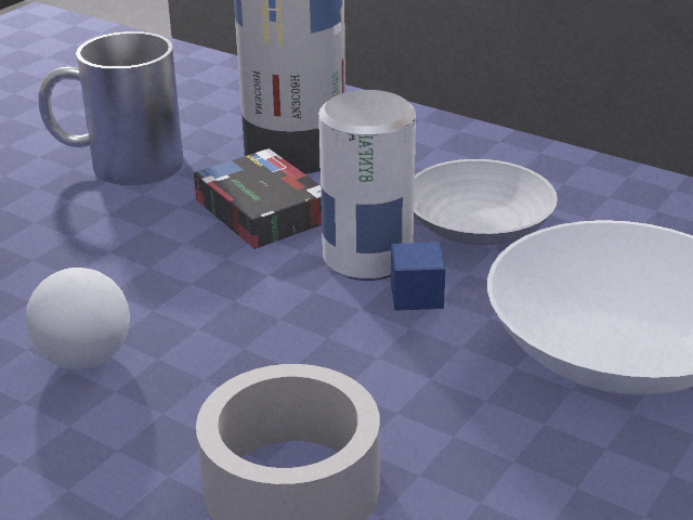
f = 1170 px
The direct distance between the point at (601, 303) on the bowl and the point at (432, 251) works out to 12.1 centimeters.
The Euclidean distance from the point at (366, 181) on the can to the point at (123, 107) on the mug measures 24.1 centimeters.
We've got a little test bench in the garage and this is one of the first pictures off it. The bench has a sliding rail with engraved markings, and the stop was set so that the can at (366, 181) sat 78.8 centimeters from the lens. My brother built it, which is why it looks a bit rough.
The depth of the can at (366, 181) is 78.8 centimeters.
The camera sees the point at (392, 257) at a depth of 80.4 centimeters.
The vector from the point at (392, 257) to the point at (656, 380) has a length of 21.1 centimeters.
